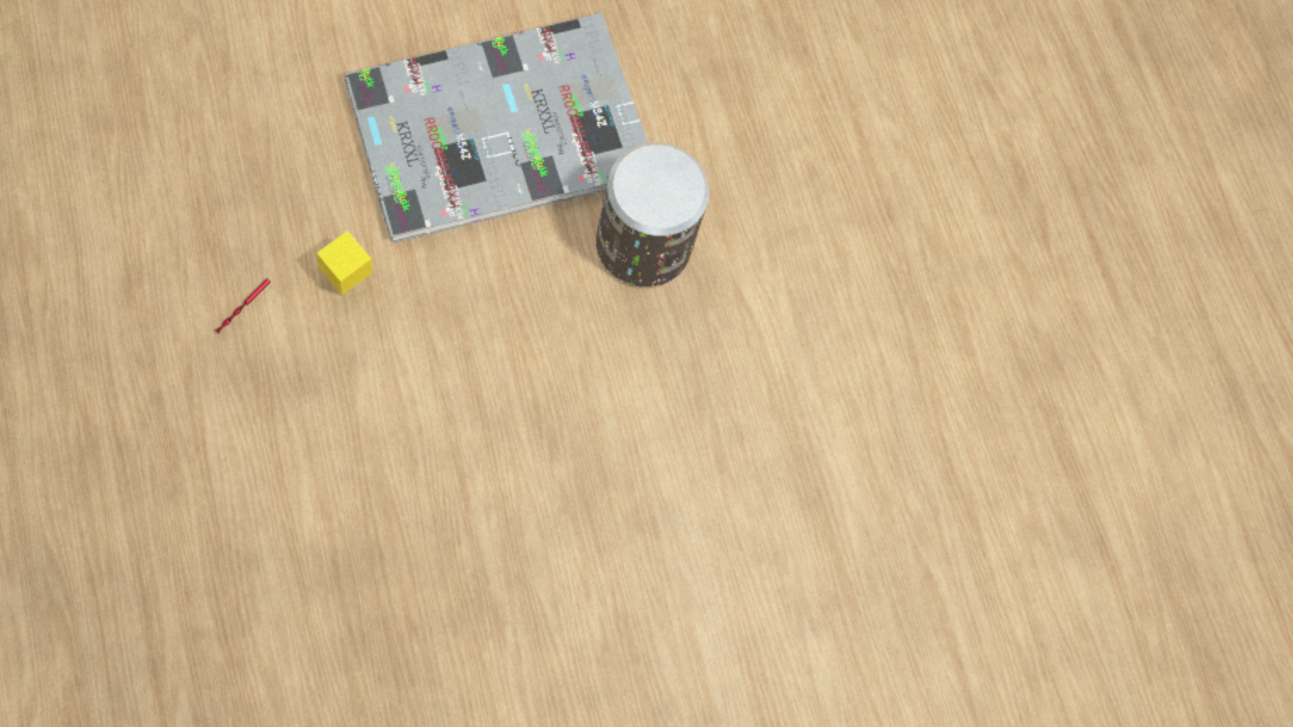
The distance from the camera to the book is 155 cm.
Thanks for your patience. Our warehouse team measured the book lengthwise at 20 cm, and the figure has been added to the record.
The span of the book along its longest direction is 20 cm.
